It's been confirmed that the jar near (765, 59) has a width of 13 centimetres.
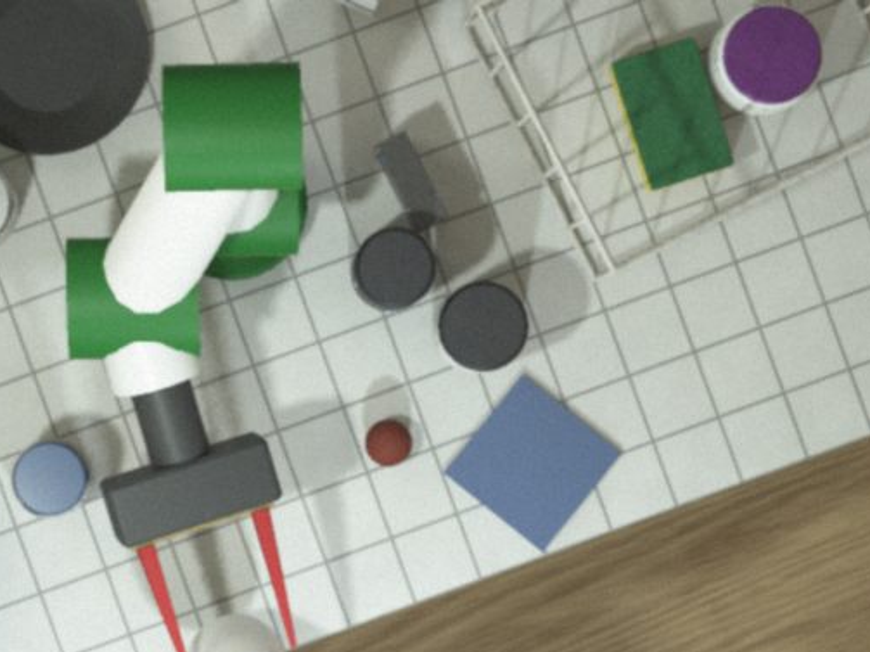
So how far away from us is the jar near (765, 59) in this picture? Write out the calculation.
Physical size: about 13.0 cm (as stated)
Edge pixels: (725, 100), (807, 18)
Size in pixels = sqrt((807 - 725)^2 + (100 - 18)^2) = 116 px
Focal length: about 4820 px
Distance from the camera = focal length * physical size / size in pixels = 4820 * 13.0 / 116 = 540.2 cm
